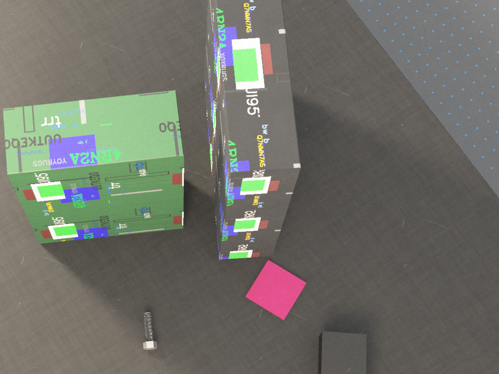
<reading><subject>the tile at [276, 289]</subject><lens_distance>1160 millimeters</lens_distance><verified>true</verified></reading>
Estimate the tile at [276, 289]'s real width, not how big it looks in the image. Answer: 46 millimeters wide.
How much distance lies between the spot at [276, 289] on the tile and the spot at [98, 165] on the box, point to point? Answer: Straight line: 295 millimeters.
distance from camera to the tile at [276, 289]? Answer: That's 1160 millimeters.
